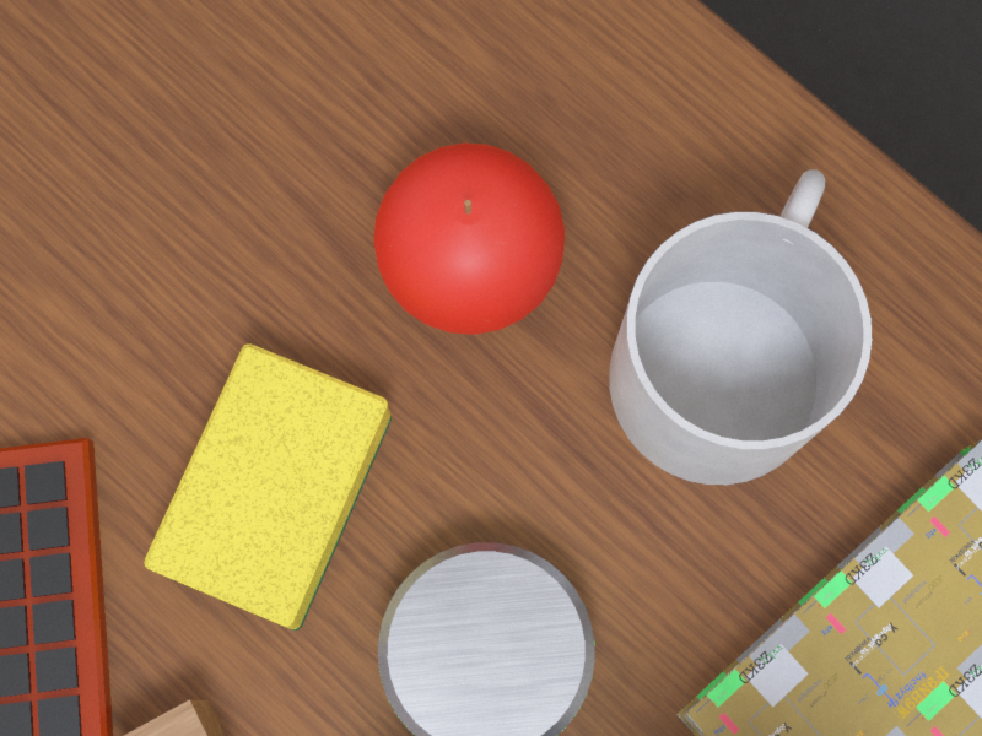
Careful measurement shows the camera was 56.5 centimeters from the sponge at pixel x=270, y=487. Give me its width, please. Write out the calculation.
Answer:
Depth = 56.5 cm (as stated)
Endpoints: (194, 452), (348, 519)
Span in pixels = sqrt((348 - 194)**2 + (519 - 452)**2) = 168 px
Focal length ~ 1530 px
Real span = depth * span in pixels / focal length = 56.5 * 168 / 1530 = 6.2 cm
